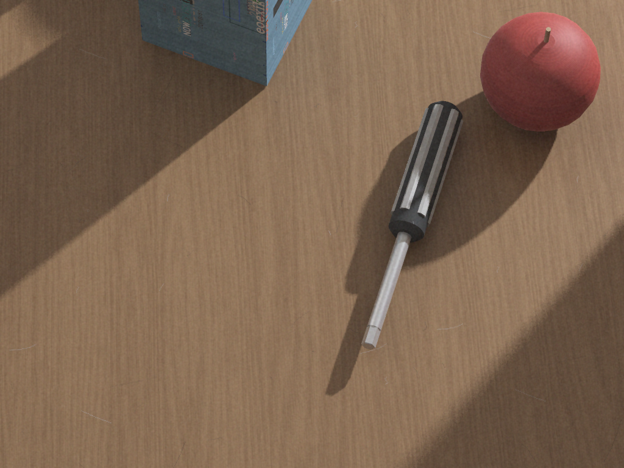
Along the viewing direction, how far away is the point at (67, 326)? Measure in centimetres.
104.1
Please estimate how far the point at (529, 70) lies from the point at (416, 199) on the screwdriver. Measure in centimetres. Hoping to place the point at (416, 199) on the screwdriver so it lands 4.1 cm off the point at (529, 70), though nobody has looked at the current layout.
8.5
